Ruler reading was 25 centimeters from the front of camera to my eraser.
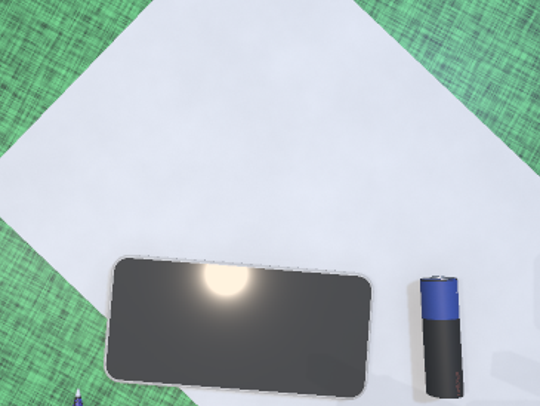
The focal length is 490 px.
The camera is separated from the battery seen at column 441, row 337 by 29 centimeters.
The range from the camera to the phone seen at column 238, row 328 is 29 centimeters.
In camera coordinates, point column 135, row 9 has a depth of 31 centimeters.
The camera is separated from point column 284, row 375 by 29 centimeters.
